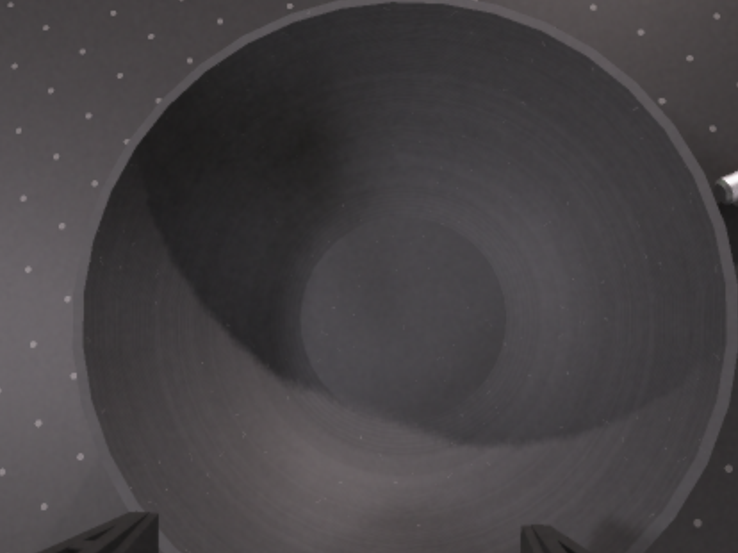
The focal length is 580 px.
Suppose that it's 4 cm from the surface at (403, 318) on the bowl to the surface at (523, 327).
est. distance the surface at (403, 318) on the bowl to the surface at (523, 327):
4 cm
